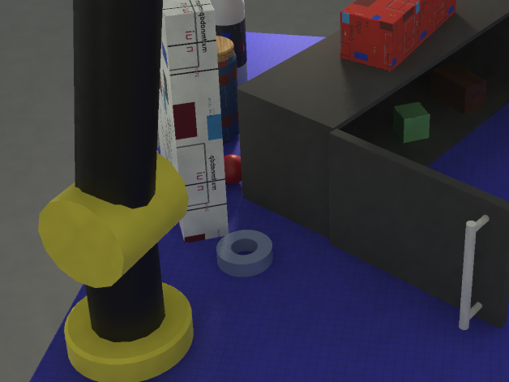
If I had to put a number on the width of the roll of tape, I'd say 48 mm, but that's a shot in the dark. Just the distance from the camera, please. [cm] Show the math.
True span ≈ 6.4 cm
Opposite edges: (217, 254), (271, 252)
Span in pixels = √((271 − 217)² + (254 − 252)²) = 54 px
Focal length ≈ 1040 px
Distance from the camera = focal length × true span / span in pixels = 1040 × 6.4 / 54 = 123.3 cm
